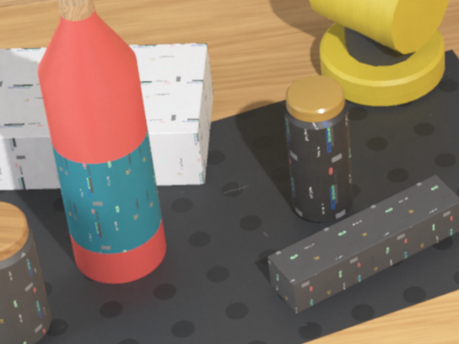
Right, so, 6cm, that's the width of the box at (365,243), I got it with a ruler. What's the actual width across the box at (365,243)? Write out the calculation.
Real size ≈ 6.0 cm (as stated)
Answer: 6.0 cm
